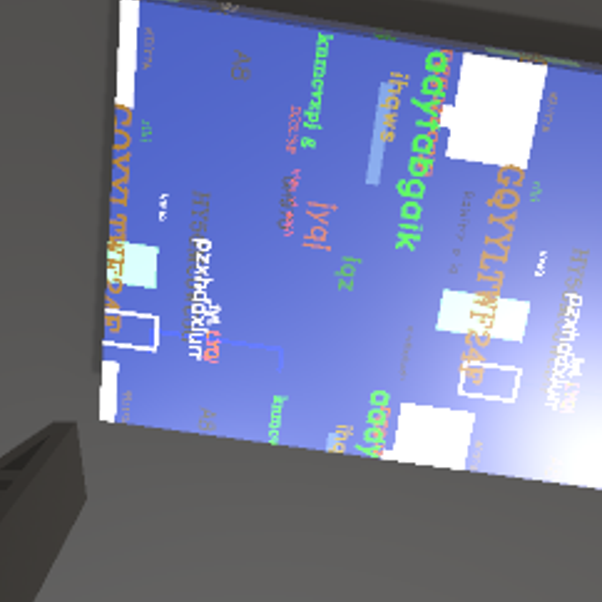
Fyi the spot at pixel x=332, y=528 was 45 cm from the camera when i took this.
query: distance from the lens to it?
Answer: 45 cm.
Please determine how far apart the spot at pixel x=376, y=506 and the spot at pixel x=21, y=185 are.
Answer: 20.6 cm.
